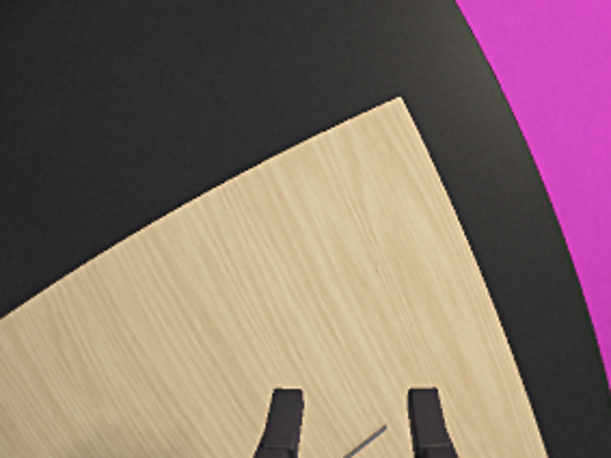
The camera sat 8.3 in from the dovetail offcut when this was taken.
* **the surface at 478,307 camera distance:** 8.5 in
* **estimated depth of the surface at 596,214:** 35.5 in
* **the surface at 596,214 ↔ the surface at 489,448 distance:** 35.5 in
